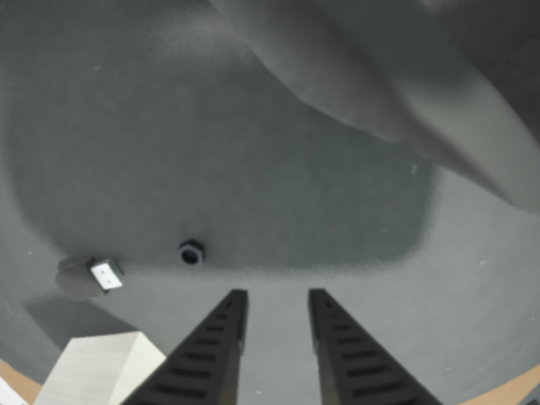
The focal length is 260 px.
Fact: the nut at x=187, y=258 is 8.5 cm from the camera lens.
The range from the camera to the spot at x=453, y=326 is 10.4 cm.
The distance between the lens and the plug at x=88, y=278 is 8.4 cm.
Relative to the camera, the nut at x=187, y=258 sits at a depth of 8.5 cm.
